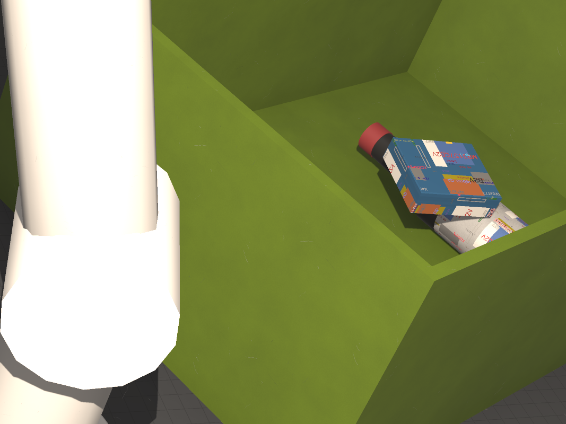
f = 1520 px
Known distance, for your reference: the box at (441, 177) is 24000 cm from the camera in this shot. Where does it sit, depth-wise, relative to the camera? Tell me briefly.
It looks closer to 135 cm, so I'd double-check that 24000 cm.

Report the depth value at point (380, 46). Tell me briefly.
About 159.1 cm from the camera.

